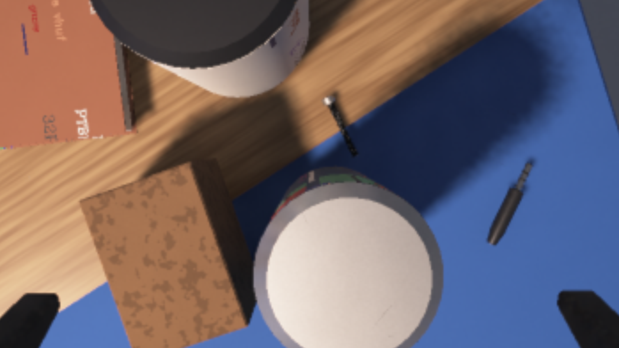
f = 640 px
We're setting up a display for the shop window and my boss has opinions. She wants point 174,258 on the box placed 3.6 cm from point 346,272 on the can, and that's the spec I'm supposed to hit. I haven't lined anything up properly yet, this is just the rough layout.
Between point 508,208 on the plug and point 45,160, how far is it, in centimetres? 22
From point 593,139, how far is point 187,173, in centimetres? 19.3
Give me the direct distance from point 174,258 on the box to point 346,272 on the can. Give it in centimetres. 8.8
